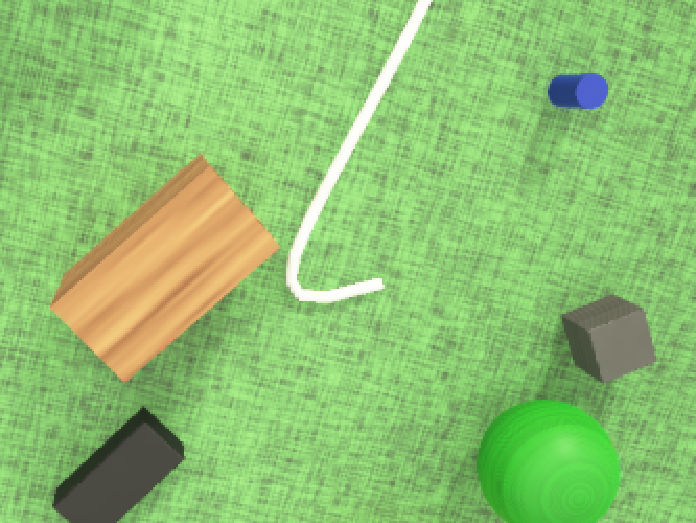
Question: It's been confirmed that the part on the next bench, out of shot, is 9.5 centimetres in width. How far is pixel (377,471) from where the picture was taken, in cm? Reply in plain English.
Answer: The camera sees pixel (377,471) at a depth of 45 centimetres.

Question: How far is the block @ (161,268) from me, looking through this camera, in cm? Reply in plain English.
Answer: The distance from the camera to the block @ (161,268) is 34.2 centimetres.

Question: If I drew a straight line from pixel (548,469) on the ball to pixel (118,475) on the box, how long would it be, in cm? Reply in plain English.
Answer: Between pixel (548,469) on the ball and pixel (118,475) on the box, the distance is 20 centimetres.

